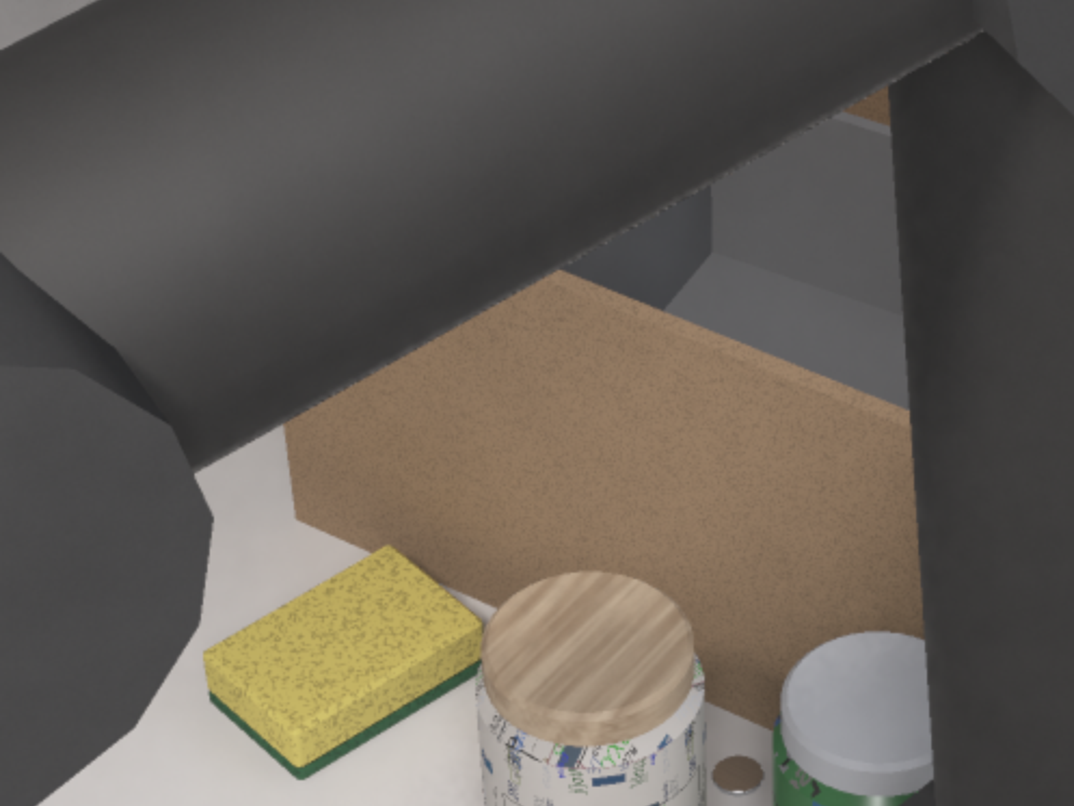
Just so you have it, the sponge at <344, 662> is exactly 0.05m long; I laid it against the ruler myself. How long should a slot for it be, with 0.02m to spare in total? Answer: 0.07m
